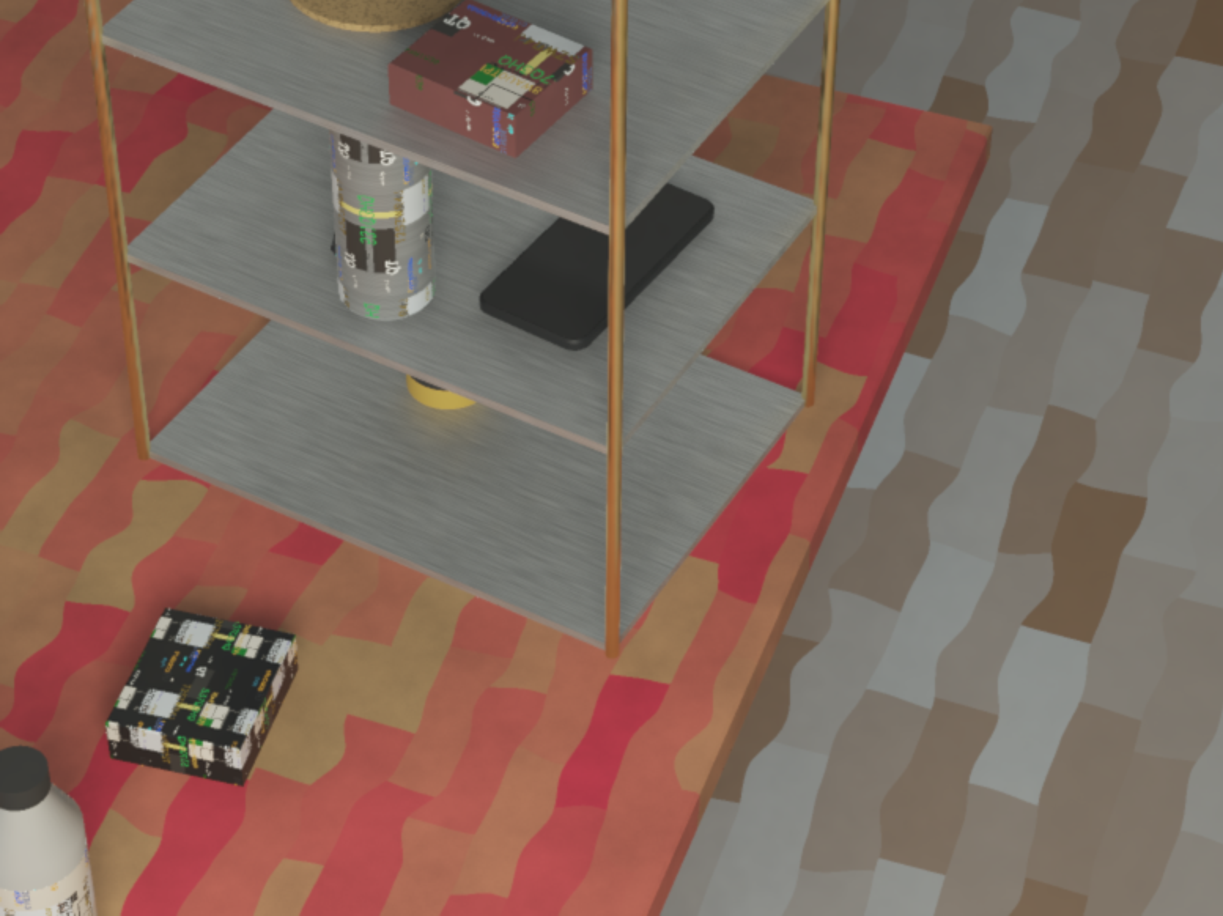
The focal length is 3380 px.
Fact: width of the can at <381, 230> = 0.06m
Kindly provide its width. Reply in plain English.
0.06m wide.

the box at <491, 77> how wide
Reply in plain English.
0.1m

